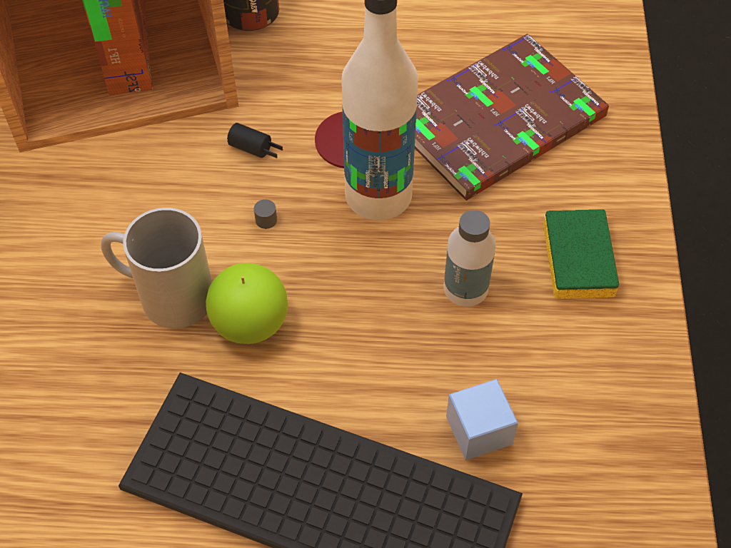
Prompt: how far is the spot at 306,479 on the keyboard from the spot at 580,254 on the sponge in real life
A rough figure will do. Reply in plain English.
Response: Roughly 38 cm in a straight line.

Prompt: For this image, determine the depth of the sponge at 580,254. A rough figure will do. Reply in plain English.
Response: It's about 118 cm away.

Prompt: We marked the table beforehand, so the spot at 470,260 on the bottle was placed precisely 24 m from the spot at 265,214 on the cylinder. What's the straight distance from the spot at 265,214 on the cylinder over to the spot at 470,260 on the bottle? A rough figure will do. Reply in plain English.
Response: That 24 m doesn't fit this picture. I'd estimate 24 cm.

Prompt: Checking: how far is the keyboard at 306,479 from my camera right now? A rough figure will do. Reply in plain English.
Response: I'd estimate 104 cm.

